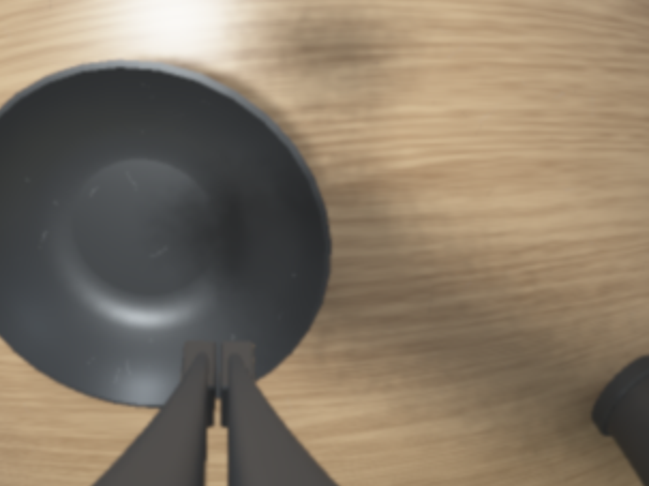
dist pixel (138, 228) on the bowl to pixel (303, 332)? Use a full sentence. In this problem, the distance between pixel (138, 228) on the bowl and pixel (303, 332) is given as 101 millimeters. A string stretched from pixel (138, 228) on the bowl to pixel (303, 332) would measure 101 millimeters.
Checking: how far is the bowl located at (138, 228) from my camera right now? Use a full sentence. The scene depth at the bowl located at (138, 228) is 229 millimeters.
